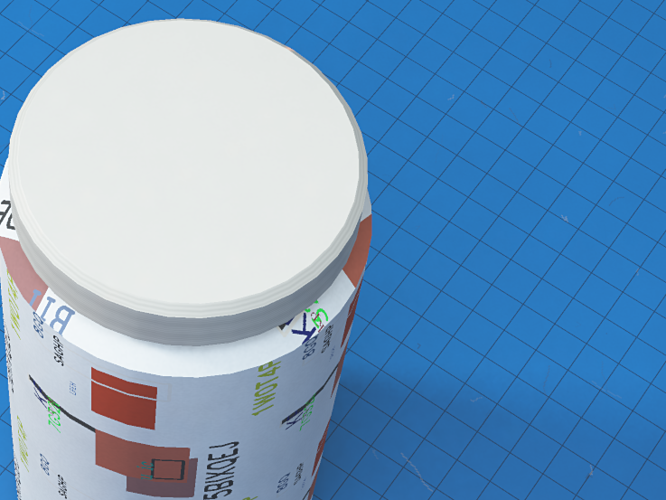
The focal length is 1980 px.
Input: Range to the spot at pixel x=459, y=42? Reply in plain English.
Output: I'd say 60 cm.
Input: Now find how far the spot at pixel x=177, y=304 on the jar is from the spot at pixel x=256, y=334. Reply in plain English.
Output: Just about 2 cm.
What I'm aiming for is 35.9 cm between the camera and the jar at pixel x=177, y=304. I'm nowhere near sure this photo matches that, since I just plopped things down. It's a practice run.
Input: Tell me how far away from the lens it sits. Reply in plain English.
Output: Its depth is about 37 cm.
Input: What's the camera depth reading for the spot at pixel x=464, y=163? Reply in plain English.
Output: The spot at pixel x=464, y=163 sits about 57.7 cm away.
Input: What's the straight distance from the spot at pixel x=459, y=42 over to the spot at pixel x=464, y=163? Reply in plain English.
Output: Around 4.4 cm.
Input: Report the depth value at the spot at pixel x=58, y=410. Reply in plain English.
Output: Roughly 41.6 cm from the viewpoint.
